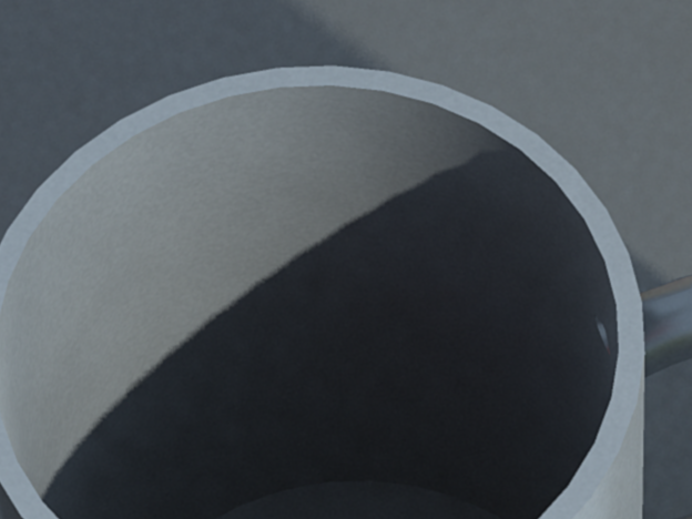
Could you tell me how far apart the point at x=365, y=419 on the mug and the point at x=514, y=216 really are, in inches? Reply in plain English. It's about 2.7 inches.
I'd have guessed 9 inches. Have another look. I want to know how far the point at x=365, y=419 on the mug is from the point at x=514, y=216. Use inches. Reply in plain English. About 2.7 inches, straight-line.
